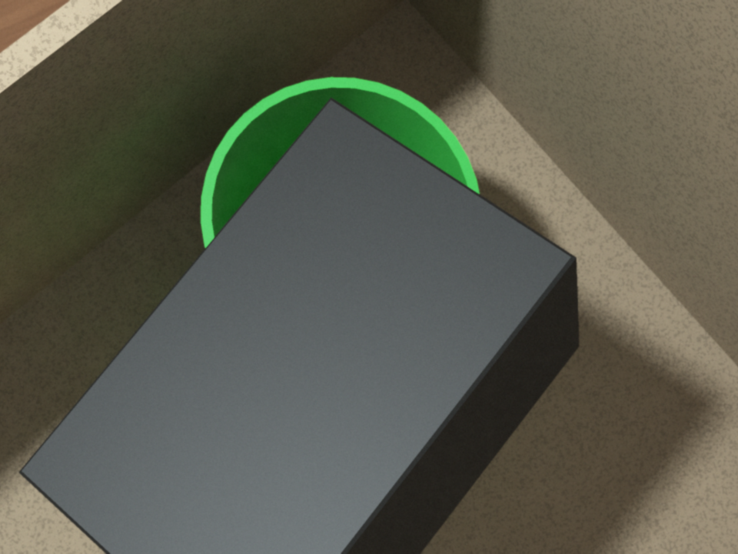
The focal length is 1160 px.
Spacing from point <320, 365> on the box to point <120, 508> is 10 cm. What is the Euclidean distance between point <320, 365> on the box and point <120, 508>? 10 cm.
